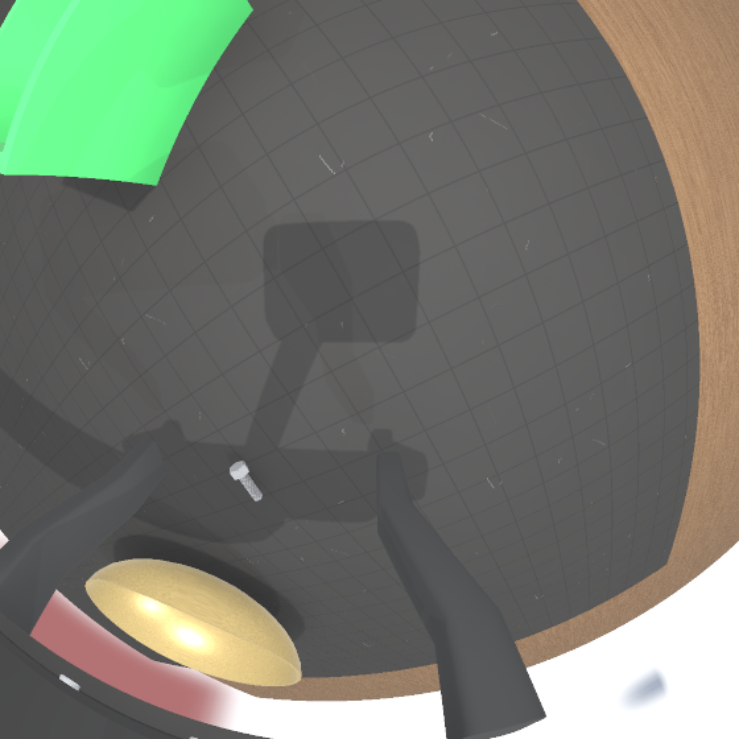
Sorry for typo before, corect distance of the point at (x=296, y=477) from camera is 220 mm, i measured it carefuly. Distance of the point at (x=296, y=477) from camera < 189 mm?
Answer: no
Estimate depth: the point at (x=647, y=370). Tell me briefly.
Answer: The point at (x=647, y=370) has a depth from the camera of 184 mm.
